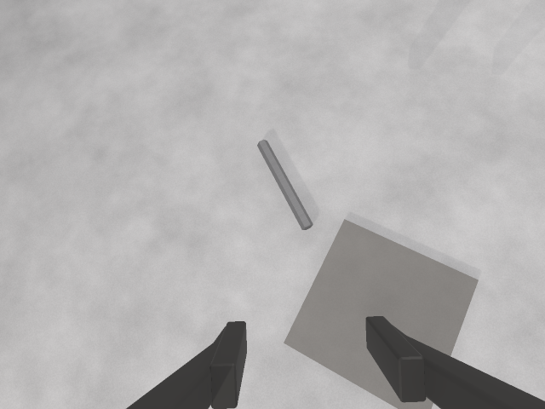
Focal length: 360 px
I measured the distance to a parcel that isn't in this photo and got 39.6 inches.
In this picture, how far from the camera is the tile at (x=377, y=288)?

9.1 inches

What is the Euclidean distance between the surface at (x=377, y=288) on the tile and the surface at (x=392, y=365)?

5.2 inches

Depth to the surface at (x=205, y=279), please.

9.9 inches

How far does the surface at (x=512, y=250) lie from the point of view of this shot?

9.2 inches

